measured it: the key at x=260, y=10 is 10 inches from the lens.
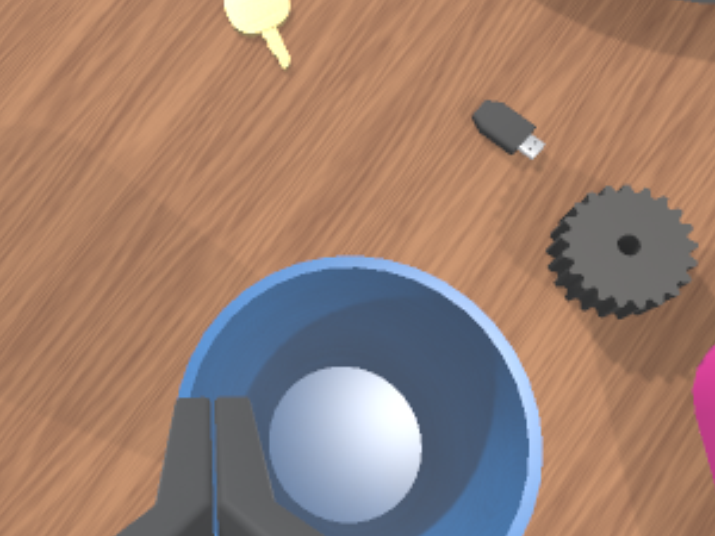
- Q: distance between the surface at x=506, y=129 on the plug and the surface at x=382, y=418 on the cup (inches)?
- Approximately 3.5 inches.
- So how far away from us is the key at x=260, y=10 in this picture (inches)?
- 10 inches.
